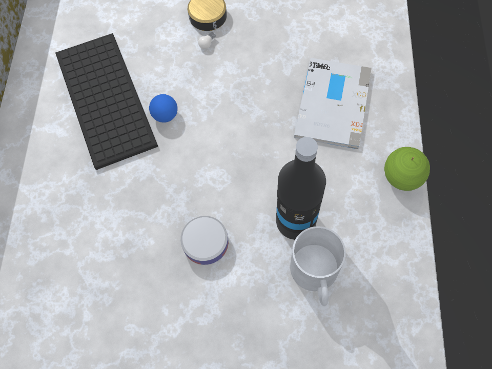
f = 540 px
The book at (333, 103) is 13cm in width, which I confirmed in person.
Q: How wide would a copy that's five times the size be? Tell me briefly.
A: Going by the figure you gave, it's 65cm.
